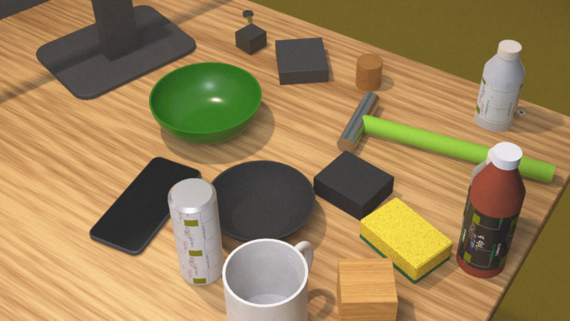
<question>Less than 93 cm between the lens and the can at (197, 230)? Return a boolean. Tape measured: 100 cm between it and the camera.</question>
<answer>false</answer>
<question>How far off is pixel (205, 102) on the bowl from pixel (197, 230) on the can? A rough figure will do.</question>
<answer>41 cm</answer>
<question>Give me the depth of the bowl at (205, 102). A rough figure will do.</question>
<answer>137 cm</answer>
